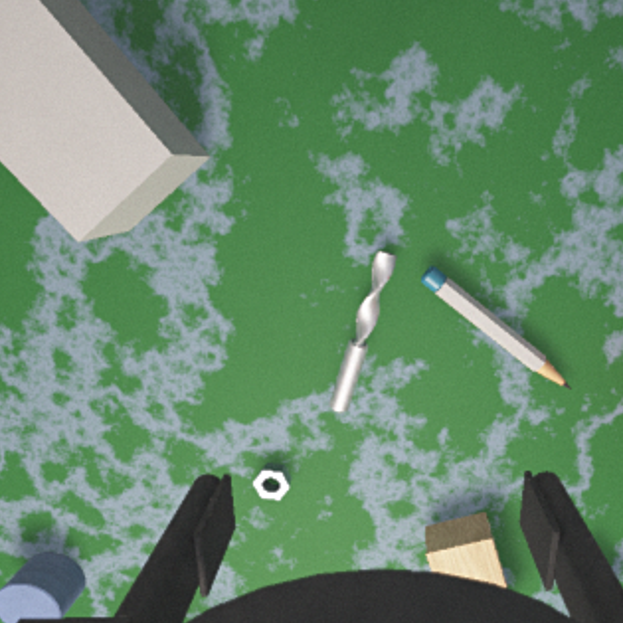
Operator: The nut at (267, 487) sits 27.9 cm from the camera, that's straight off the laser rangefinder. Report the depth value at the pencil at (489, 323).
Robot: Approximately 22.9 cm.
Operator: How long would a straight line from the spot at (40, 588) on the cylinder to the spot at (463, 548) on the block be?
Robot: Approximately 22.6 cm.
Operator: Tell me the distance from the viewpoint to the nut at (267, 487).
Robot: 27.9 cm.
